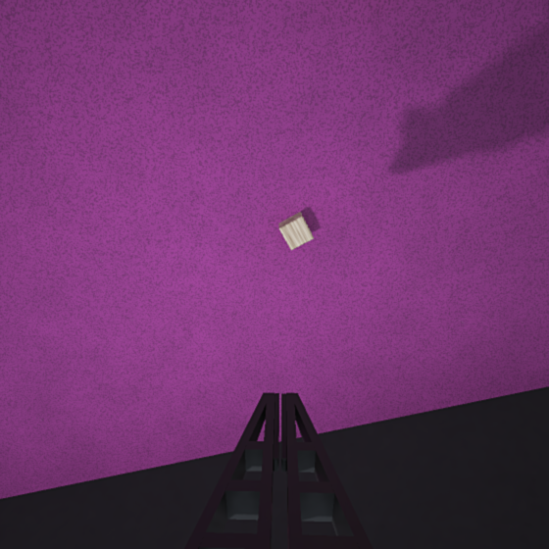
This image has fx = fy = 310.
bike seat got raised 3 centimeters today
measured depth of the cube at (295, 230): 33 centimeters.
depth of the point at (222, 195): 35 centimeters.
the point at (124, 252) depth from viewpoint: 37 centimeters.
